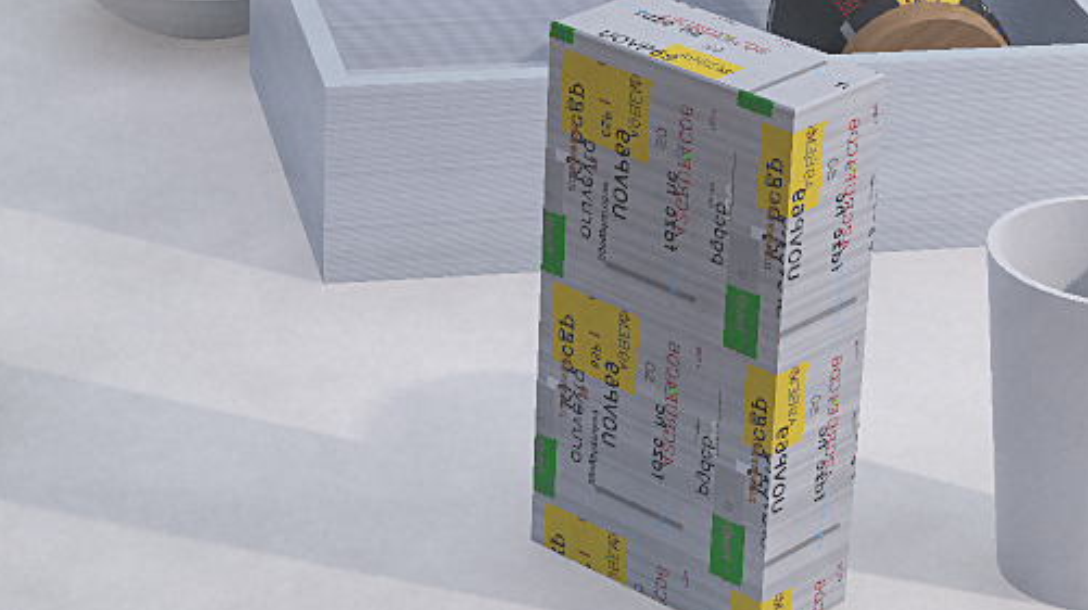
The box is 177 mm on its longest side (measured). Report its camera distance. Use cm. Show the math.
True span = 17.7 cm (your figure)
Endpoints: (674, 609), (720, 16)
Span in the image = √((720 − 674)² + (609 − 16)²) = 595 px
Focal length ≈ 3650 px
Depth = focal length × true span ÷ span in the image = 3650 × 17.7 ÷ 595 = 108.6 cm
